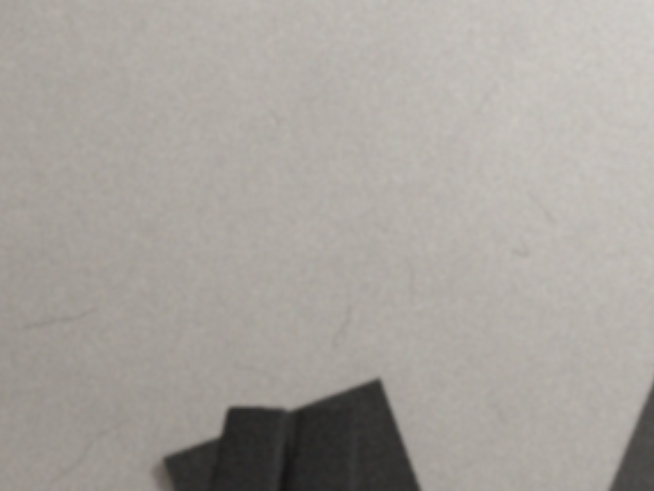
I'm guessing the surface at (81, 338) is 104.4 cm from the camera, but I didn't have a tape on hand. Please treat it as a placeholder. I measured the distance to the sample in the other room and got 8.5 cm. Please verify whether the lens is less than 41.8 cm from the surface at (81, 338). Yes
